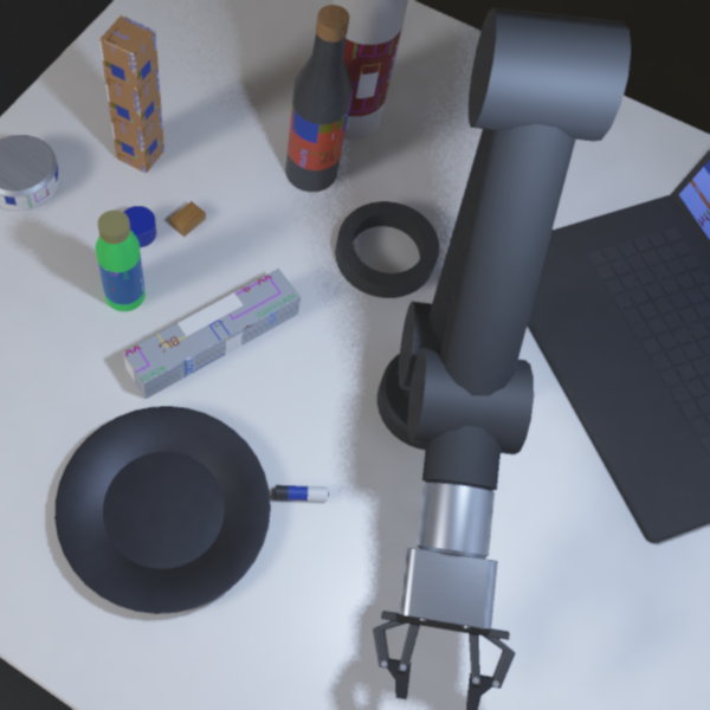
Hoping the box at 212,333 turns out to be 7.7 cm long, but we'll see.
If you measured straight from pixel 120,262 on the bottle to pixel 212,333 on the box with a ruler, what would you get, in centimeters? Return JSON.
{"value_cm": 11.6}
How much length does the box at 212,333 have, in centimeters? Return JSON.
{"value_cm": 18.9}
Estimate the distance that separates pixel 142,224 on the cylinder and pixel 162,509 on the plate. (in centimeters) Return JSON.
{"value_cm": 31.3}
